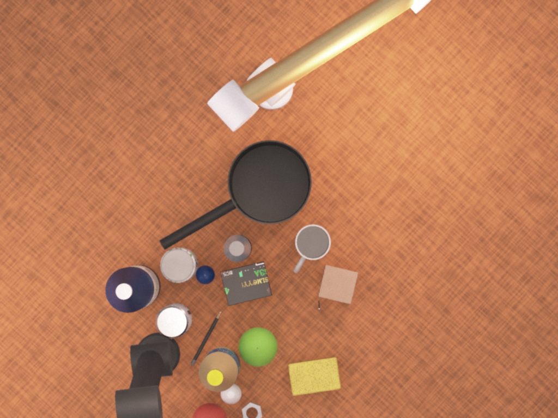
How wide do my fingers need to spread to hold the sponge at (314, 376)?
approx. 0.06 m
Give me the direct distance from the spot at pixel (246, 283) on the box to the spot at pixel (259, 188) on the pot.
approx. 0.2 m
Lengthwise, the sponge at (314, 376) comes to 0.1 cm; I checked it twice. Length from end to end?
About 0.1 m, going by the photo. Is 0.1 cm a typo?
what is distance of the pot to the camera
approx. 3.33 m
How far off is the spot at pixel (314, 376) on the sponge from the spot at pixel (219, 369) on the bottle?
approx. 0.3 m
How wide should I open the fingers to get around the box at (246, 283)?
approx. 0.09 m
